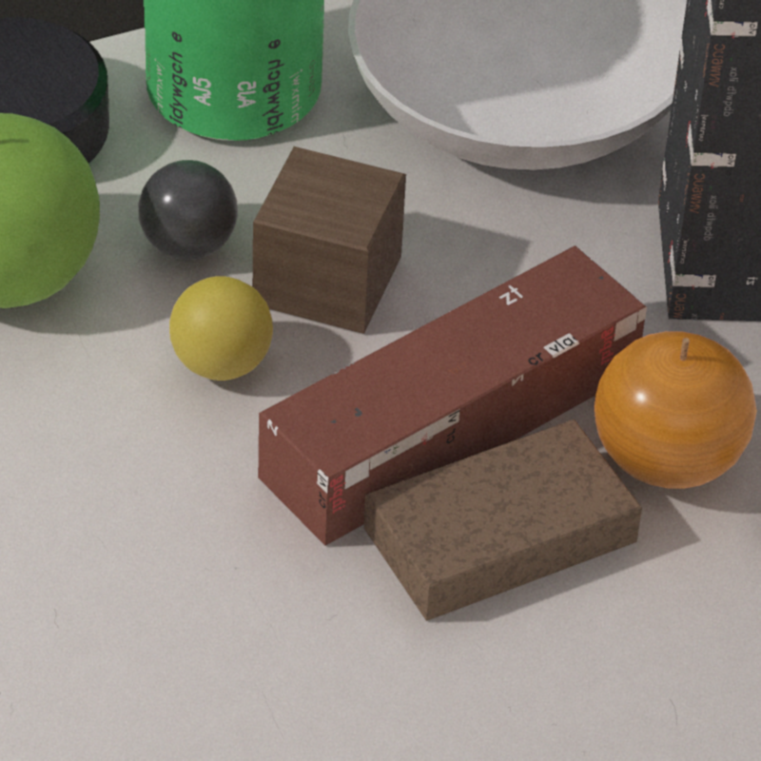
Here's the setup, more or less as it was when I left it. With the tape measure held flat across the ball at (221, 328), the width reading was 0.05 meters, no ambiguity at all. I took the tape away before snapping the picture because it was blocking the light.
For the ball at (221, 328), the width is 0.05 meters.
